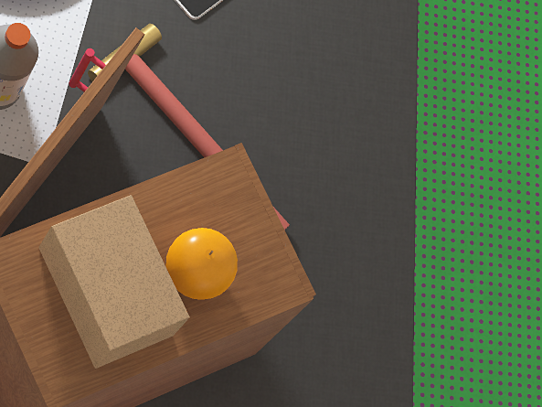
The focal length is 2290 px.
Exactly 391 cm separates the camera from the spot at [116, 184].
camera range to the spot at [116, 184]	391 cm.
